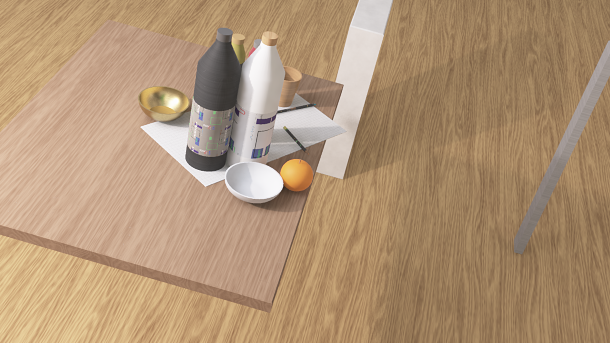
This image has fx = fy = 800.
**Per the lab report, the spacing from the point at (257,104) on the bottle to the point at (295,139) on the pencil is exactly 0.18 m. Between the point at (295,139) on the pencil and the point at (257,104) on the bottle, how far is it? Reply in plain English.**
0.18 m

